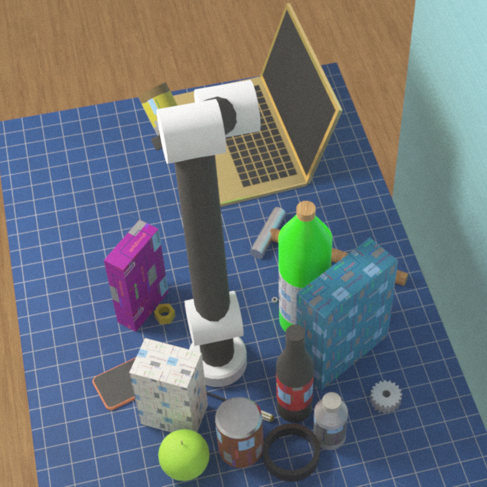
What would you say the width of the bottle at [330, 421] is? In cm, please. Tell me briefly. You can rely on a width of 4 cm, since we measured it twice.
It's 4 cm.
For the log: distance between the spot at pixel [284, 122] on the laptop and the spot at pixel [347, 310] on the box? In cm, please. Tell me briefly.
47 cm
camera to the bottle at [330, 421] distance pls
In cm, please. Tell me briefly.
It's 134 cm away.
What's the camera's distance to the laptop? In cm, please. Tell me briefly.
Depth: 171 cm.
